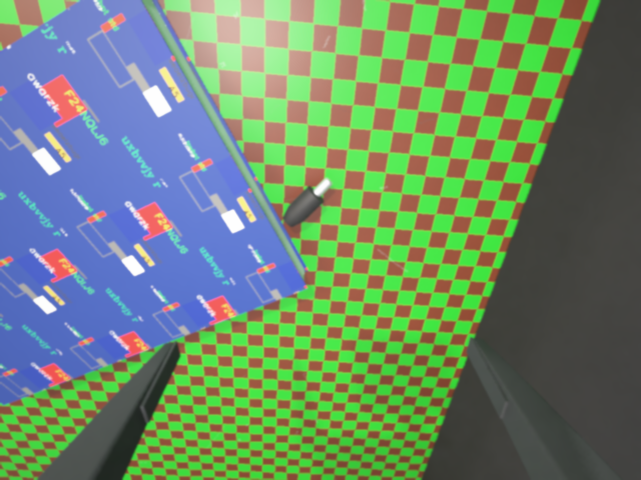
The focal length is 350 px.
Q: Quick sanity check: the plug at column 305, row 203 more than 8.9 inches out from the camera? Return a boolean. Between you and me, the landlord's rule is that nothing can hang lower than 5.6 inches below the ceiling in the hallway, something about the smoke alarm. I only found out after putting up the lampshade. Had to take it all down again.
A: False.
